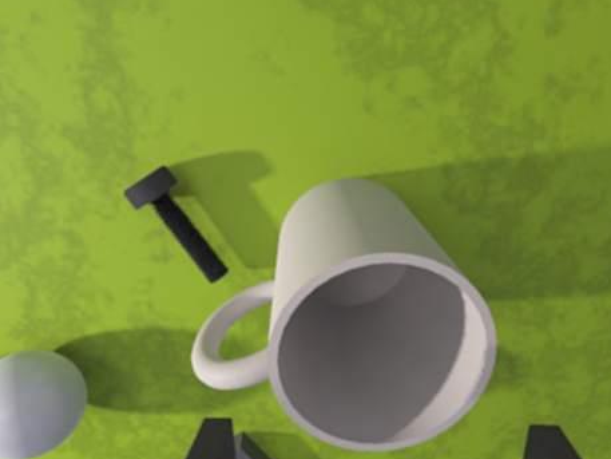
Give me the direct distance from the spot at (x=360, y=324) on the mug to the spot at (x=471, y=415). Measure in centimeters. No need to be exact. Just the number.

11

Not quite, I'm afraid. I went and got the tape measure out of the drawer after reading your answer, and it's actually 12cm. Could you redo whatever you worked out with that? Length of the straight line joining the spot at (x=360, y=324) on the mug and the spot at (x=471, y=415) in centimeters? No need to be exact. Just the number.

12

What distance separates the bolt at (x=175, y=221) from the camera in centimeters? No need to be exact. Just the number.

24

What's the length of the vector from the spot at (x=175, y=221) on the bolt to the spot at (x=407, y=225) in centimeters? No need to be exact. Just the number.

12

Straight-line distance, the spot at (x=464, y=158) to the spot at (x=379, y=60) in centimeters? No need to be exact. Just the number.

7

